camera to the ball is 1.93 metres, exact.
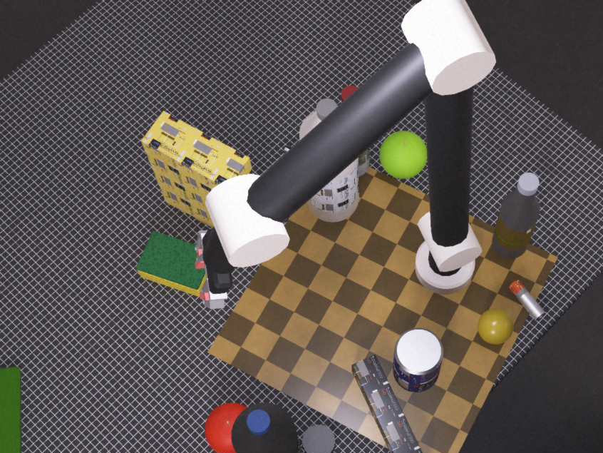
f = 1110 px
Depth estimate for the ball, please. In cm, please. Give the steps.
Depth: about 193.0 cm (given)
No estimate is needed, so the answer is 193.0 cm.
